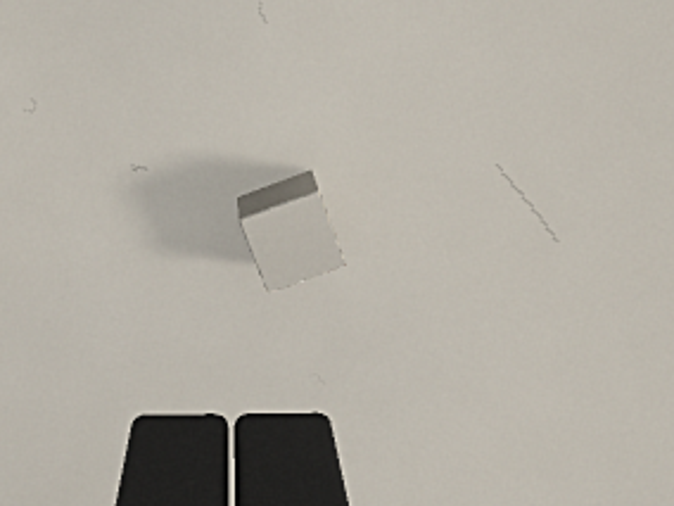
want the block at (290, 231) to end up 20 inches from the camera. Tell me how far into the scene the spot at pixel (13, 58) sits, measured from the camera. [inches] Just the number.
7
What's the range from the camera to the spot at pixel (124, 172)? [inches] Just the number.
7
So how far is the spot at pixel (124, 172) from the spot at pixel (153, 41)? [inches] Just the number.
1
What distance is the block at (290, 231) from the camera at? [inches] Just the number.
7
